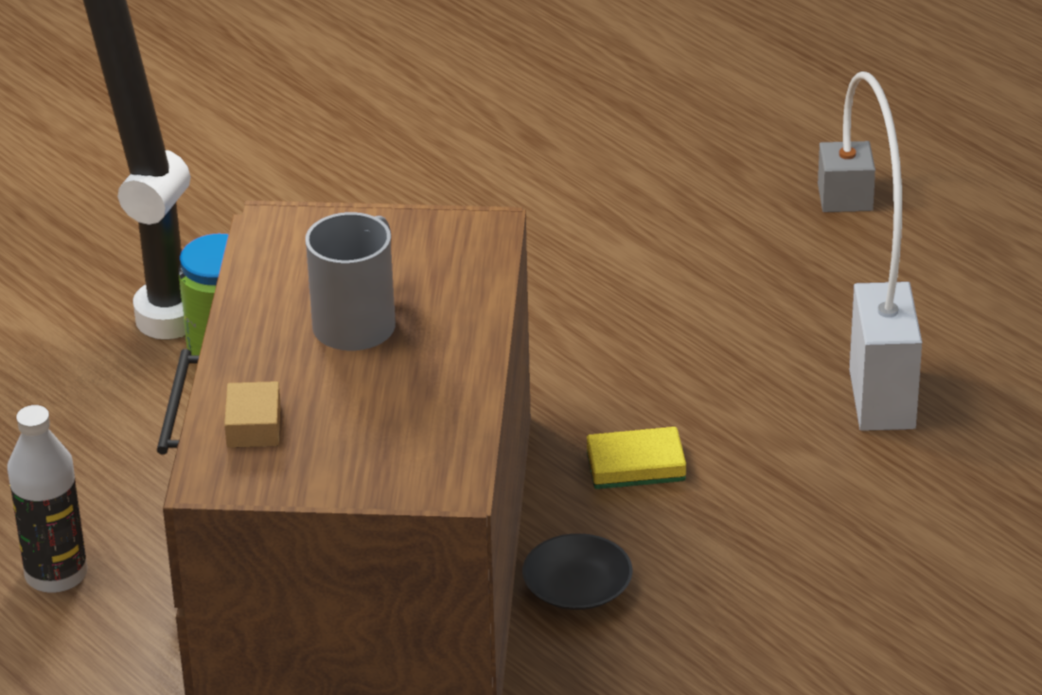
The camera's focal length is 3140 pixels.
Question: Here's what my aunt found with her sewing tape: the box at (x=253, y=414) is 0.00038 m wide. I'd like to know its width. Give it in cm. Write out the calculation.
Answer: 0.00038 m can't be right, so I'll go by the picture.
Depth ≈ 285.6 cm
Edge pixels: (225, 415), (279, 413)
Apparent size = √((279 - 225)² + (415 - 413)²) = 54 px
Actual size = depth · apparent size / focal length = 285.6 · 54 / 3140 = 4.9 cm
